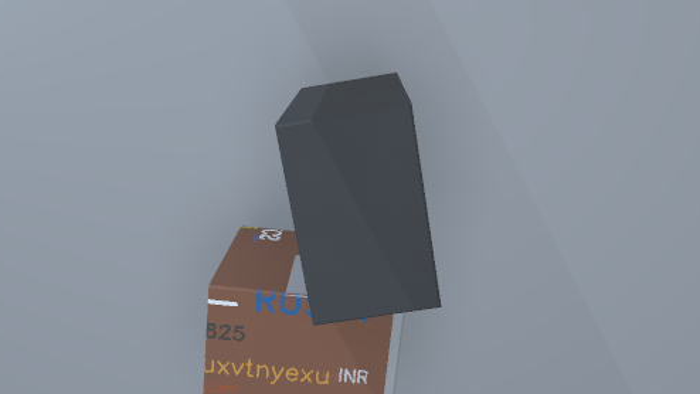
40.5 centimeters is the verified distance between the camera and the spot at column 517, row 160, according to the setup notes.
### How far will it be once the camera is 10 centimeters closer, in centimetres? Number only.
30.5

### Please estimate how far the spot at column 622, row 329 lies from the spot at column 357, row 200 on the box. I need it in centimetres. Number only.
23.2

